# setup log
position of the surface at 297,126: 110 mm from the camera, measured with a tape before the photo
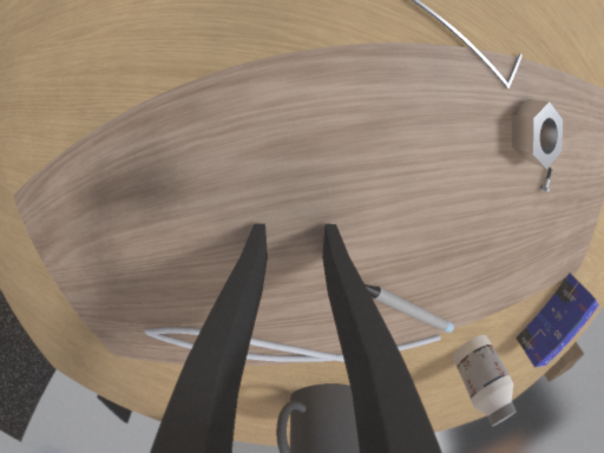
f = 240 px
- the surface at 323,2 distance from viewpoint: 82 mm
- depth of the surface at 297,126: 110 mm
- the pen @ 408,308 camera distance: 157 mm
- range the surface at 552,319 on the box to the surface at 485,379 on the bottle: 138 mm
